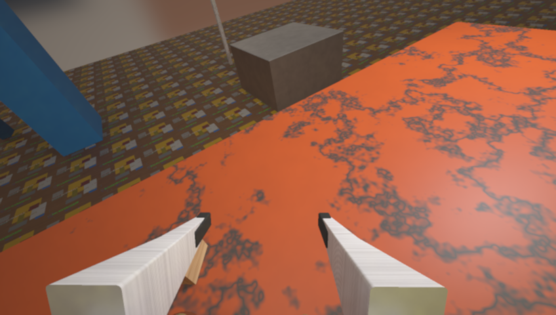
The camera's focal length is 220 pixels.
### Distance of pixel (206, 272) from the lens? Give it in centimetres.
The camera depth at pixel (206, 272) is 19.5 centimeters.

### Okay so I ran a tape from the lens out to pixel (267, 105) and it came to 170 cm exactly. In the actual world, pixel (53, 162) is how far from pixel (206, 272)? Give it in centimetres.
From pixel (53, 162) to pixel (206, 272) it is 207 centimeters.

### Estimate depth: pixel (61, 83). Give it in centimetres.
Along the camera's viewing axis, pixel (61, 83) is 152.8 centimeters out.

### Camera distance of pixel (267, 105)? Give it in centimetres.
The camera is separated from pixel (267, 105) by 170 centimeters.

